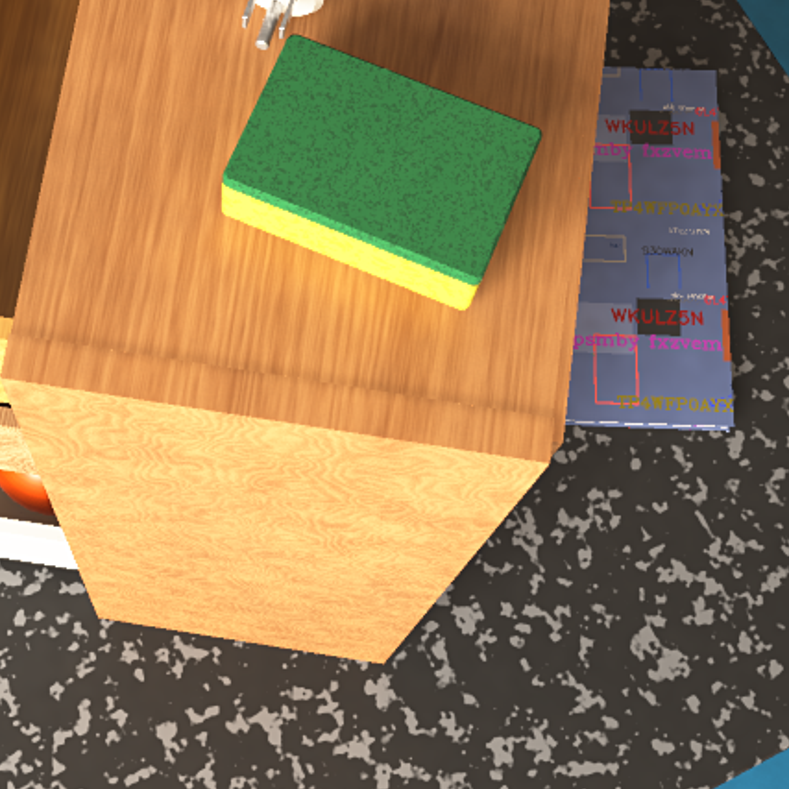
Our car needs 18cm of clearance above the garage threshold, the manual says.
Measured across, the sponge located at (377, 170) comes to 6.1cm.
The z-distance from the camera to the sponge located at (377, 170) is 47.4cm.
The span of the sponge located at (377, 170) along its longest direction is 8.6cm.
